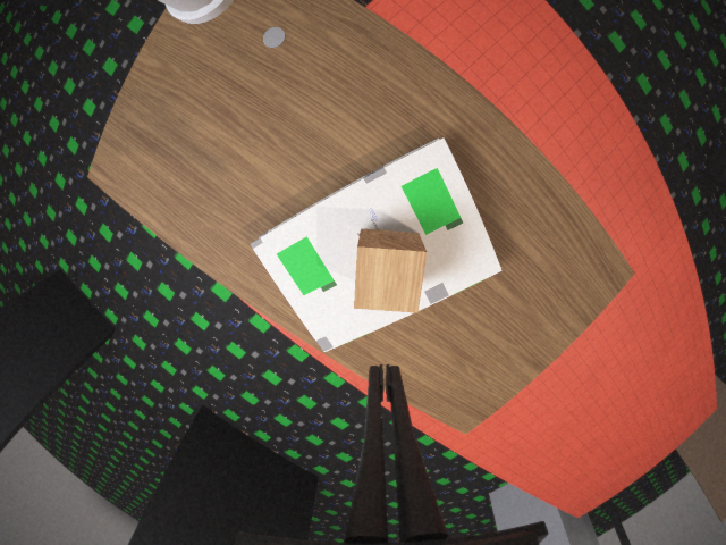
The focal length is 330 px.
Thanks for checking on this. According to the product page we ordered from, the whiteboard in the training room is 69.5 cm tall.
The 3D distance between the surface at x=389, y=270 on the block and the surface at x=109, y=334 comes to 168.6 cm.
